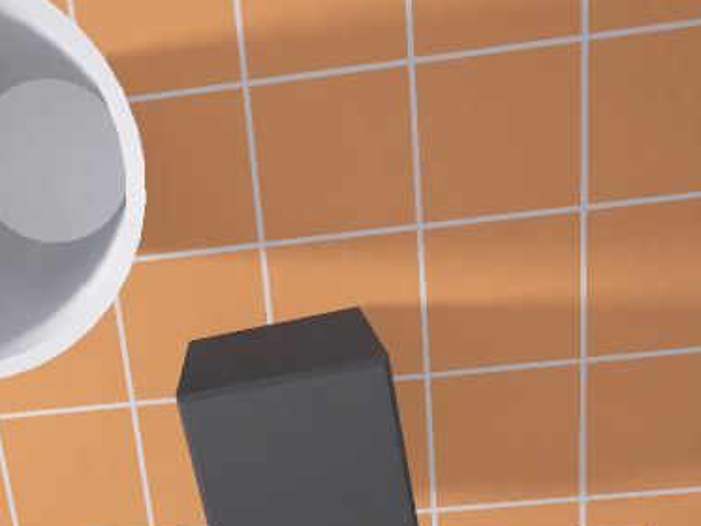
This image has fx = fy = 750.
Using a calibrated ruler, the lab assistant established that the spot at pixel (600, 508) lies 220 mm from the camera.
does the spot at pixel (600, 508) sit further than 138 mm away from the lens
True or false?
true
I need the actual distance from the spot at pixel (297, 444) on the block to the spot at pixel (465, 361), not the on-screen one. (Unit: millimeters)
65
